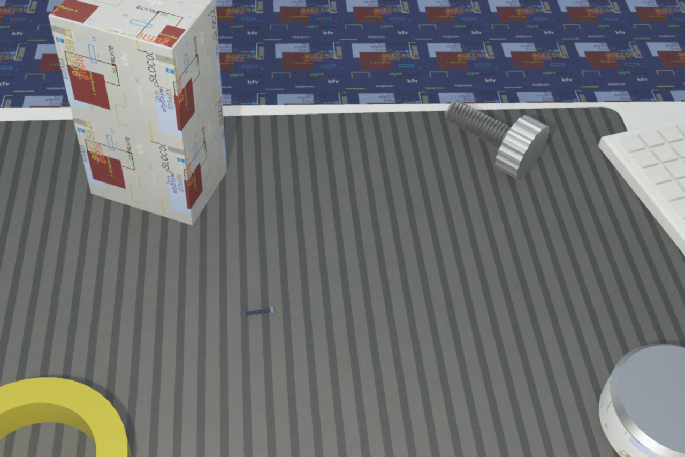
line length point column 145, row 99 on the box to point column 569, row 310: 328 millimetres
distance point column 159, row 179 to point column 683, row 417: 383 millimetres
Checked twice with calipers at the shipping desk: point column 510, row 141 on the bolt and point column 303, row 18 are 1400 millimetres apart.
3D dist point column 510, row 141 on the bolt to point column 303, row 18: 1400 millimetres
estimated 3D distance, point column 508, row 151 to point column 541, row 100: 1232 millimetres
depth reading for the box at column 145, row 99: 534 millimetres
